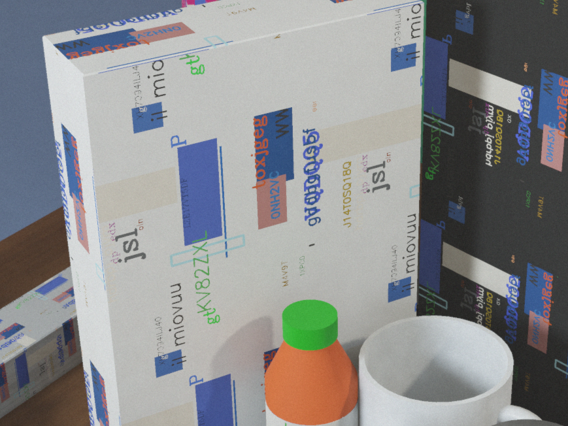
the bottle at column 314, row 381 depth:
73 cm
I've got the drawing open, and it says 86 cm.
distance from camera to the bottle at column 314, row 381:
86 cm
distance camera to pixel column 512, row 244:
95 cm
